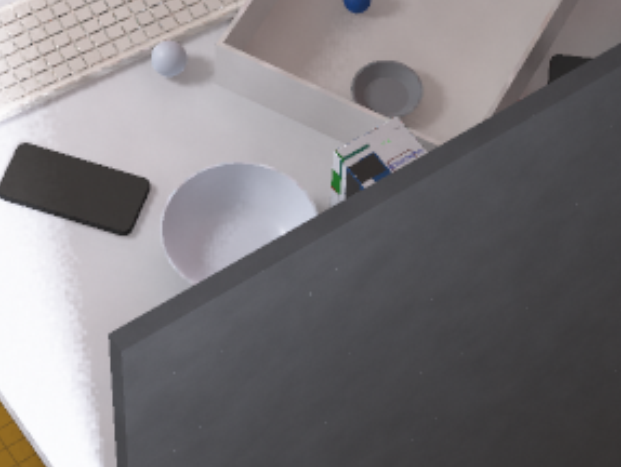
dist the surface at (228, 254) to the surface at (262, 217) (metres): 0.06
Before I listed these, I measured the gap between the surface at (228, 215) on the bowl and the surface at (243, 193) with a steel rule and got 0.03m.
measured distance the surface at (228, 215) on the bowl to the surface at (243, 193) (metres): 0.03
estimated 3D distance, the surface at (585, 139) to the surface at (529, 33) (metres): 0.61
